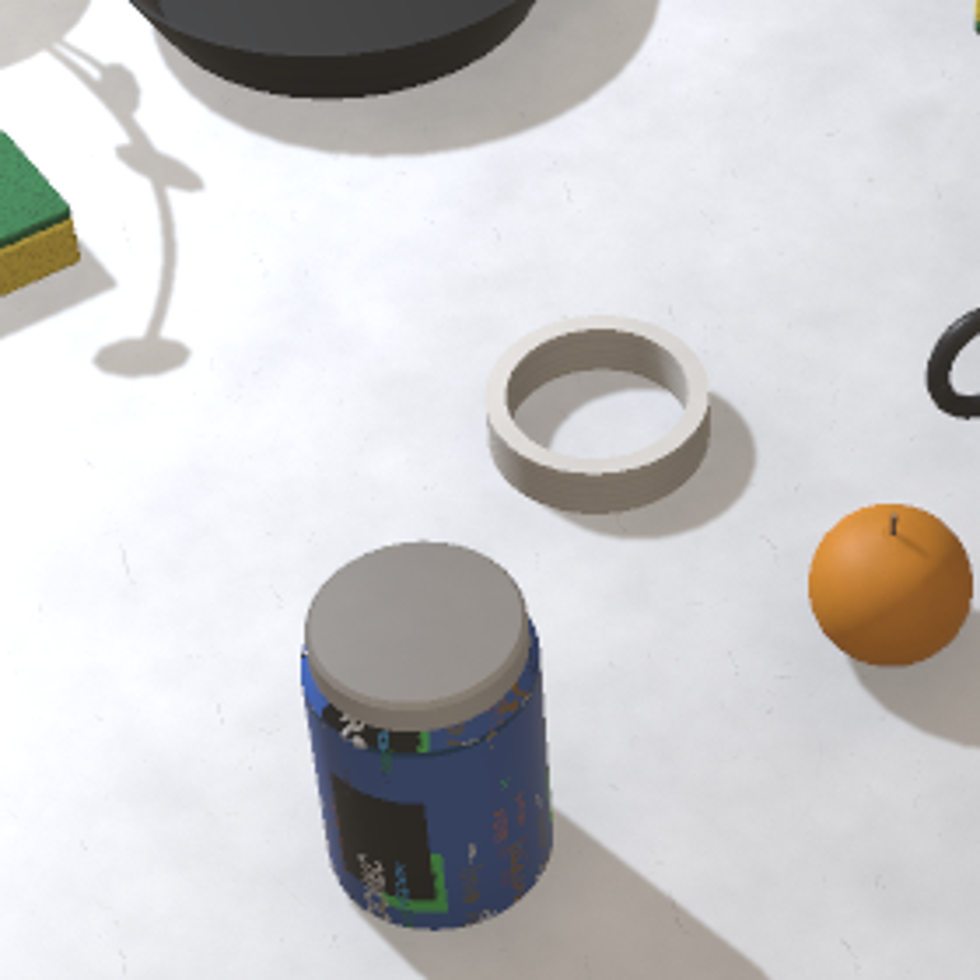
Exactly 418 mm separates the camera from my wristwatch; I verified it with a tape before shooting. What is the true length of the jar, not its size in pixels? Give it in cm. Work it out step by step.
Depth ≈ 111.1 cm
Edges: (411, 543), (440, 930)
Apparent size = sqrt((440 - 411)^2 + (930 - 543)^2) = 388 px
Focal length ≈ 3140 px
True size = depth * apparent size / focal length = 111.1 * 388 / 3140 = 13.7 cm
